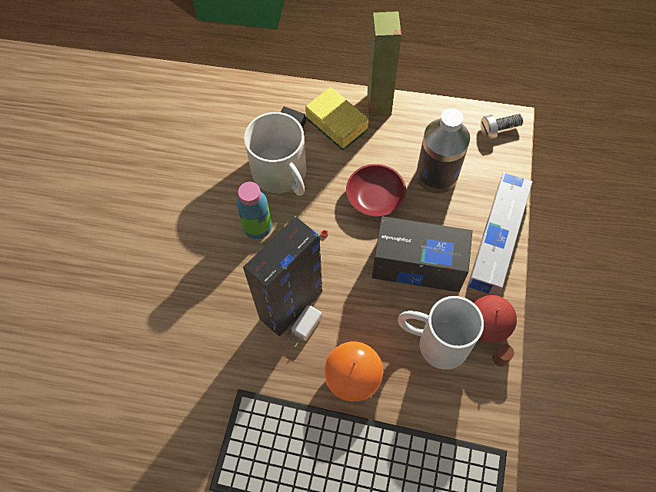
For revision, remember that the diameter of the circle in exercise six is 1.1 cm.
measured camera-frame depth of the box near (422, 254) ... 89.6 cm
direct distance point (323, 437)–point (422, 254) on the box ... 27.4 cm
